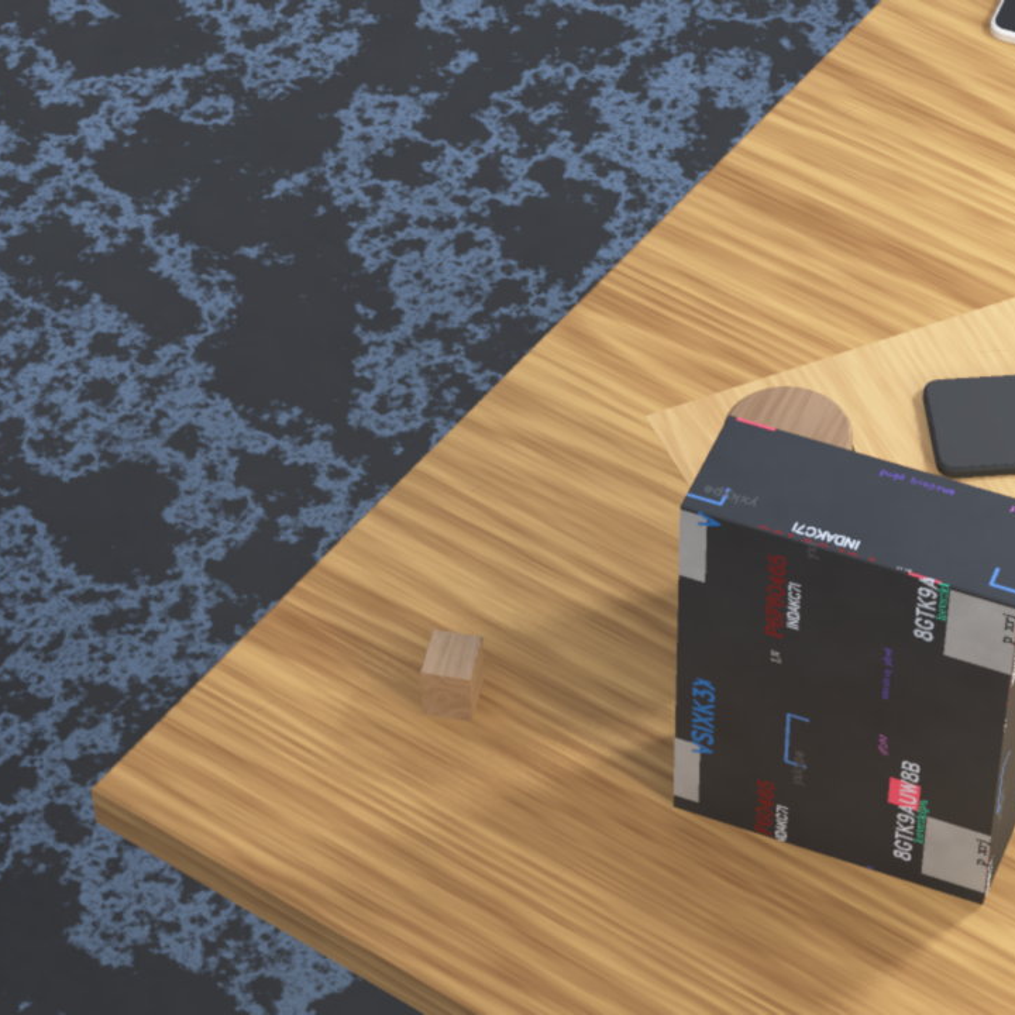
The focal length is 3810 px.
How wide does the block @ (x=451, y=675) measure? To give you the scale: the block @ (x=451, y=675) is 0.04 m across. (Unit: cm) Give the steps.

Real size ≈ 4.0 cm (your figure)
So the width is 4.0 cm.
